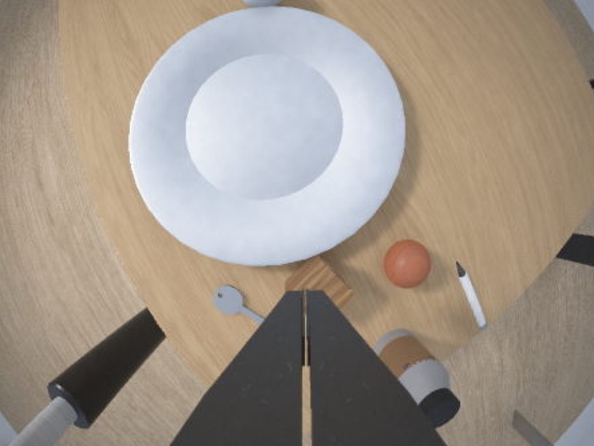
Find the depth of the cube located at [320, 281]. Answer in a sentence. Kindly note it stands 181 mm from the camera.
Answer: The distance from the camera to the cube located at [320, 281] is 181 mm.
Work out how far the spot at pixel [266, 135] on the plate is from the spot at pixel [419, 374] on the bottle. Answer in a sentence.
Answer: Measured in 3D, the distance from the spot at pixel [266, 135] on the plate to the spot at pixel [419, 374] on the bottle is 228 mm.
